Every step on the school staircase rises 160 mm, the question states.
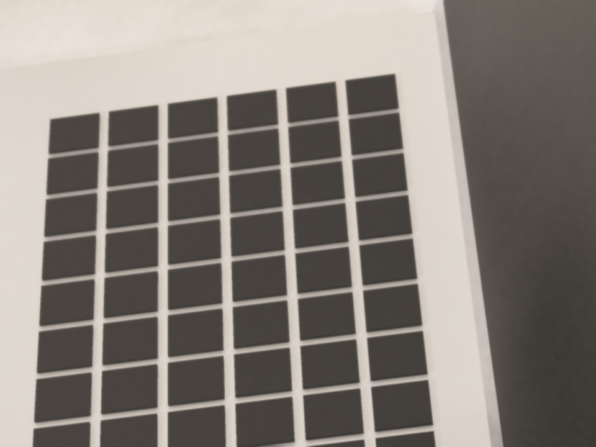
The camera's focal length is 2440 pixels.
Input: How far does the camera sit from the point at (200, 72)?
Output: 786 mm.
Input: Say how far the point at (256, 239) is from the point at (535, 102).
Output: 105 mm.
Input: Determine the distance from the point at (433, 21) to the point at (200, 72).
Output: 77 mm.
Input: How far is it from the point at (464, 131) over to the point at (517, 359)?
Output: 109 mm.
